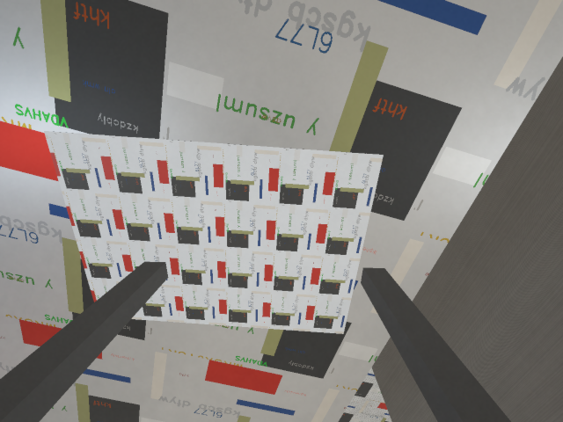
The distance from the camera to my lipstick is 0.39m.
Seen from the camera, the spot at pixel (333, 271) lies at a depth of 0.22m.
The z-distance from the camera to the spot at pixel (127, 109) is 0.17m.
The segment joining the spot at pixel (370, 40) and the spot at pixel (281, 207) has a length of 0.15m.
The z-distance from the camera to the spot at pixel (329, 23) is 0.15m.
